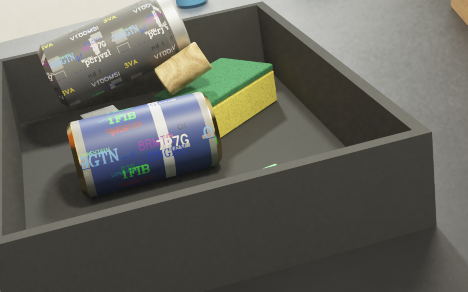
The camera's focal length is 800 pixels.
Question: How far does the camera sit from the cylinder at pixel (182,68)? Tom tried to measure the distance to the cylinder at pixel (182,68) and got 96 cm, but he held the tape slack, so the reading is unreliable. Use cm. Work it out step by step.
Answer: Real span ≈ 2.9 cm
Endpoints: (174, 55), (191, 81)
Span in pixels = √((191 − 174)² + (81 − 55)²) = 31 px
Distance from the camera = focal length × real span ÷ span in pixels = 800 × 2.9 ÷ 31 = 74.8 cm
